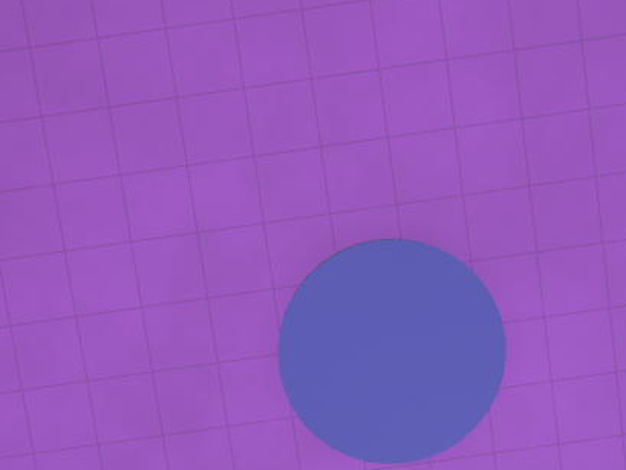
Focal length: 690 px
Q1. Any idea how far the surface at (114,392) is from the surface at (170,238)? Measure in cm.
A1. It comes to 6.8 centimetres.

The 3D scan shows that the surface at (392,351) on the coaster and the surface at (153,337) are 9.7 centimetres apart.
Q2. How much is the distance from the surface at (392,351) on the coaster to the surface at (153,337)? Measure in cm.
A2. 9.7 centimetres

